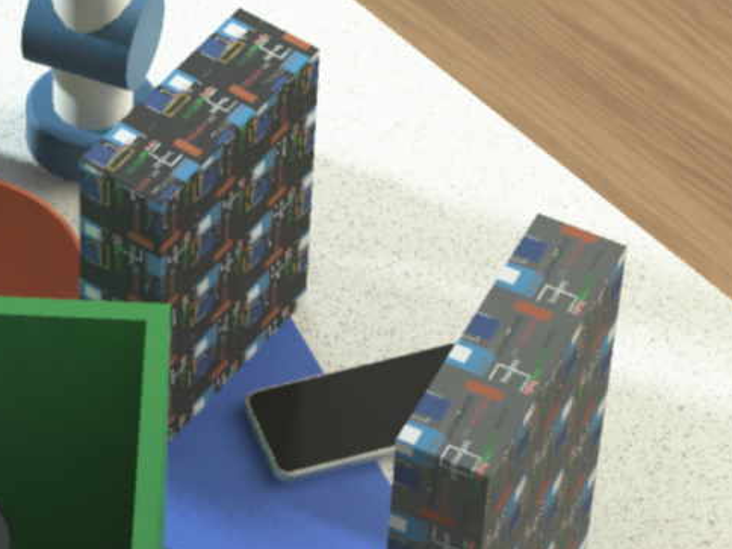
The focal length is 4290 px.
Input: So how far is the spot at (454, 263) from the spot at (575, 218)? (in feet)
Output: 0.3
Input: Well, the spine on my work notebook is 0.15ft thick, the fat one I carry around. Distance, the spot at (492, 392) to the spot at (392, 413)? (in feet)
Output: 1.1
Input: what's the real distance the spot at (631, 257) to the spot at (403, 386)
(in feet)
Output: 0.6
